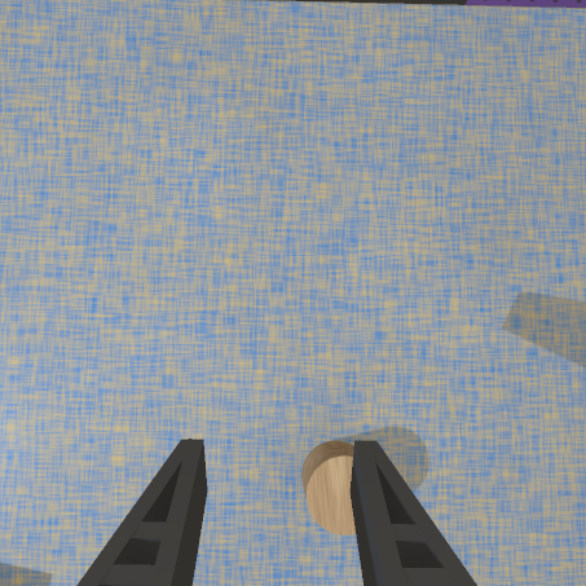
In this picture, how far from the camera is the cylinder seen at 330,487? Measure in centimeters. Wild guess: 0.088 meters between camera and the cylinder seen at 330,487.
roughly 20.6cm
